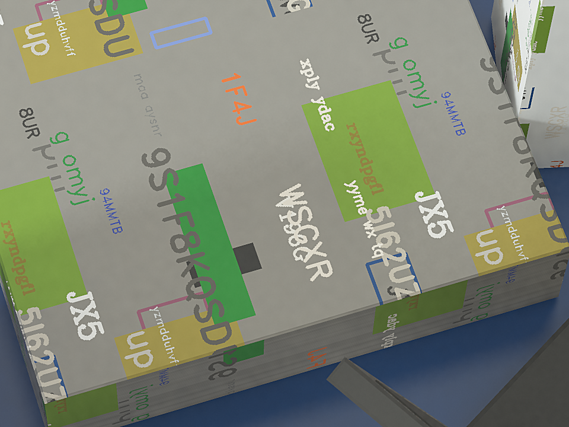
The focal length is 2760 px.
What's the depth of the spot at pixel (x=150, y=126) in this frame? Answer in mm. 966 mm
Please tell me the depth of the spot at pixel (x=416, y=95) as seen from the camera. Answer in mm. 974 mm
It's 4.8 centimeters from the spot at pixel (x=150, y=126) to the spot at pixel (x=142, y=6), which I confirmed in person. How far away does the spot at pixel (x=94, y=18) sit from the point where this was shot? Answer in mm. 978 mm
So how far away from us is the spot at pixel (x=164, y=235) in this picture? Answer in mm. 941 mm
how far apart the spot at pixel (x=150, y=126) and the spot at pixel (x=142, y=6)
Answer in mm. 48 mm
